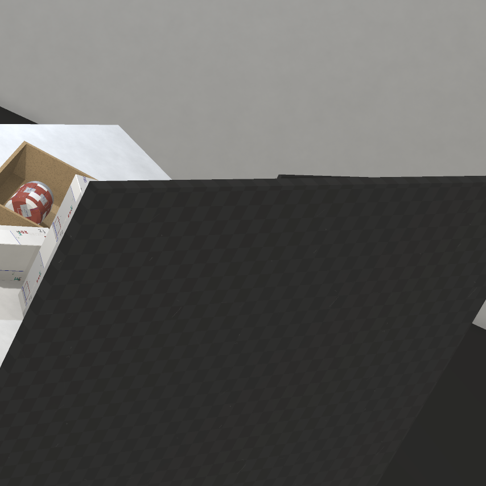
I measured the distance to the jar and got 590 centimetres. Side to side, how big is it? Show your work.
Distance ~ 590.0 cm (from the question)
Edges: (17, 191), (50, 209)
Apparent size = sqrt((50 - 17)**2 + (209 - 191)**2) = 38 px
Focal length ~ 2410 px
True size = distance * apparent size / focal length = 590.0 * 38 / 2410 = 9.3 cm
